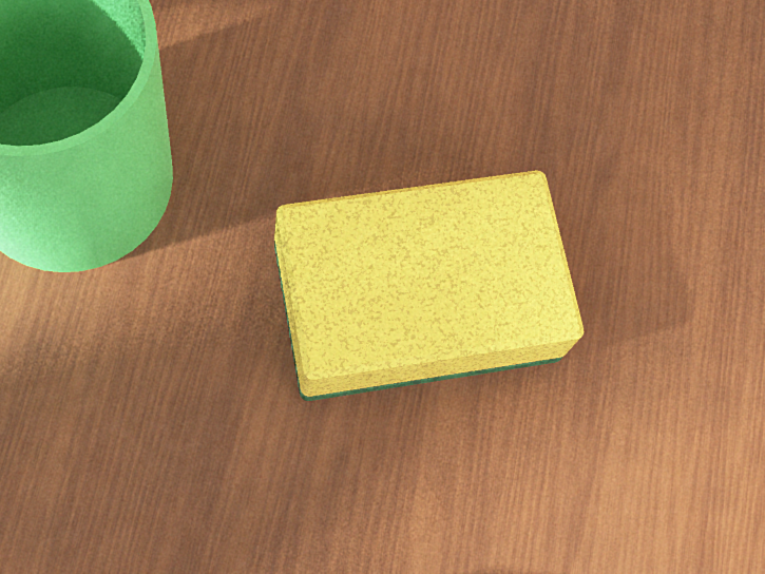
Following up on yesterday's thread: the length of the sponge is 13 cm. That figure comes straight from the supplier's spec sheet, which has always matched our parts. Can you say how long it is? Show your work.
Real span = 13.0 cm (as stated)
No estimate is needed, so the answer is 13.0 cm.
